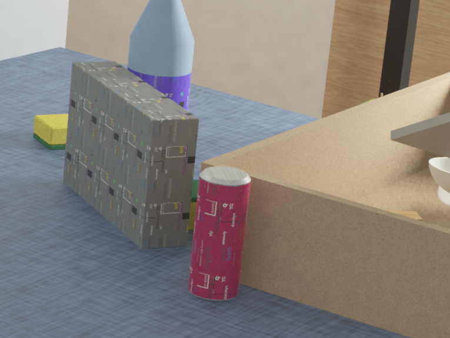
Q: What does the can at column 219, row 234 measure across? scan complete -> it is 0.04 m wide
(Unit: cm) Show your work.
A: True size ≈ 4.0 cm (from the question)
No estimate is needed, so the answer is 4.0 cm.
